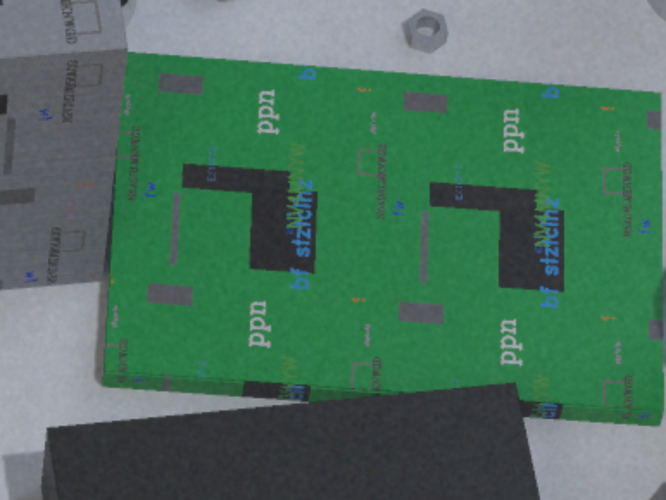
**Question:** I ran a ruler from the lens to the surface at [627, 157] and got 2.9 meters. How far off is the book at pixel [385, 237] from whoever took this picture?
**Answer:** The distance between the lens and the book at pixel [385, 237] is 2.86 meters.

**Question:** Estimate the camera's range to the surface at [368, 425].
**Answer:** In camera coordinates, the surface at [368, 425] has a depth of 2.73 meters.

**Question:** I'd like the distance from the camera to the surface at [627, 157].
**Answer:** The range from the camera to the surface at [627, 157] is 2.9 meters.

